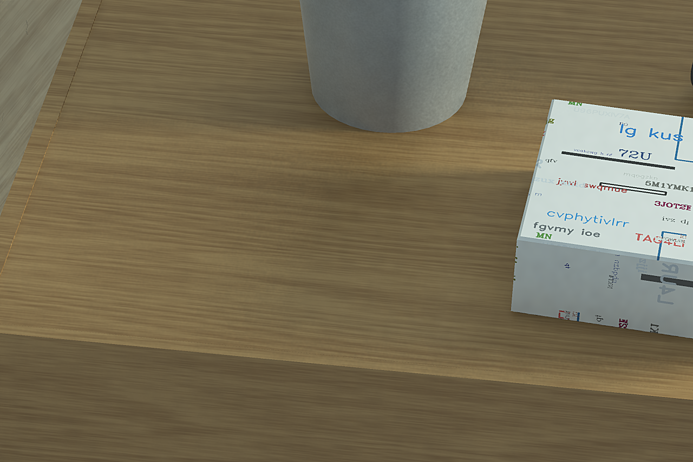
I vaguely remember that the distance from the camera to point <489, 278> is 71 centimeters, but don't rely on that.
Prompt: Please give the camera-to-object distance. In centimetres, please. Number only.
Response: 70.1

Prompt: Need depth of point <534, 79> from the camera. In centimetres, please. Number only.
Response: 78.1

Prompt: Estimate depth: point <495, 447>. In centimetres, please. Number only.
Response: 68.1

